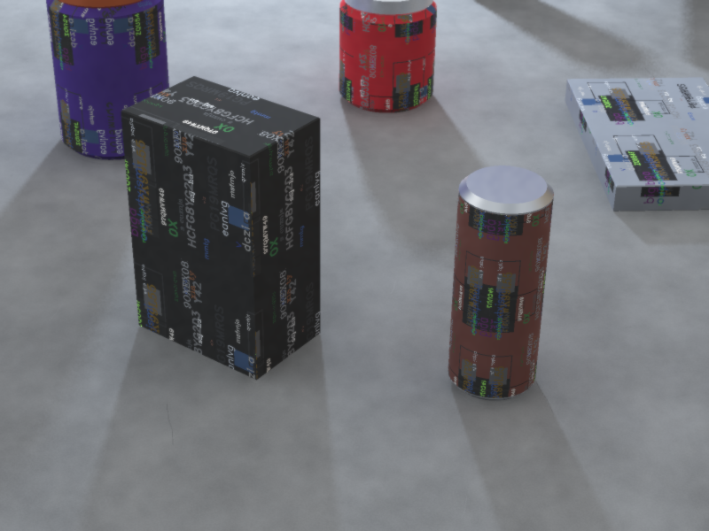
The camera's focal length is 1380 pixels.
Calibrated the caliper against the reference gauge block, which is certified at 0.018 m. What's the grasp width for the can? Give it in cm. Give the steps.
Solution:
Depth ~ 78.7 cm
Opposite edges: (453, 278), (544, 287)
Span in pixels = sqrt((544 - 453)**2 + (287 - 278)**2) = 91 px
Physical span = depth * span in pixels / focal length = 78.7 * 91 / 1380 = 5.2 cm
